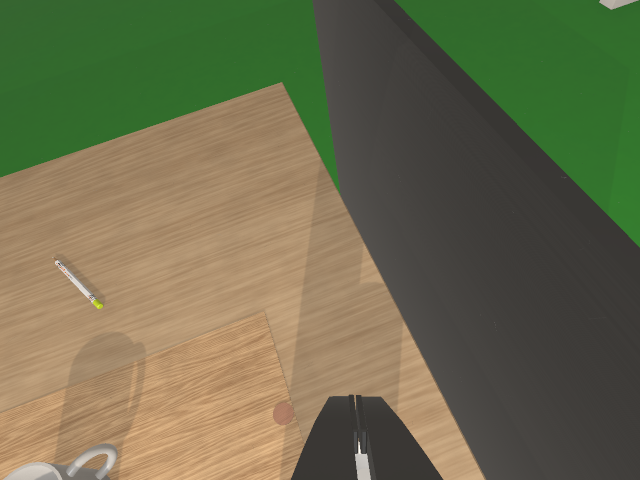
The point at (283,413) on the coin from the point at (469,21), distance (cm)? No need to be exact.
about 267 cm
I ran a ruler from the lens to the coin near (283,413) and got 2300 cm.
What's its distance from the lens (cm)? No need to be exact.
I think there's been a mix-up: it looks like 48 cm, not 2300 cm.
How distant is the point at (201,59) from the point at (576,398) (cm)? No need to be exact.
about 279 cm
